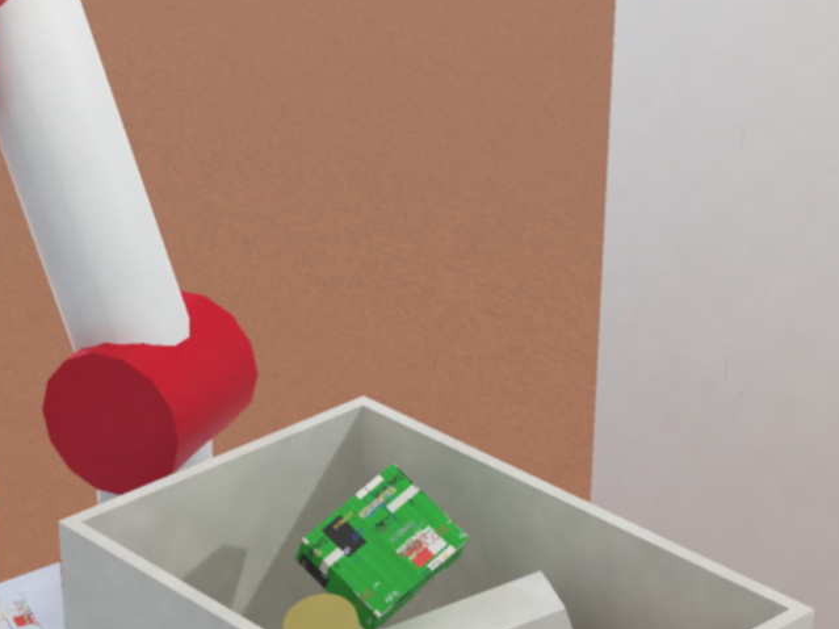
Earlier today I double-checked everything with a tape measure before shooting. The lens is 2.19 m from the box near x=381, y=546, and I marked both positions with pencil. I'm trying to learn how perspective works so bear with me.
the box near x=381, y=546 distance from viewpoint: 2.19 m
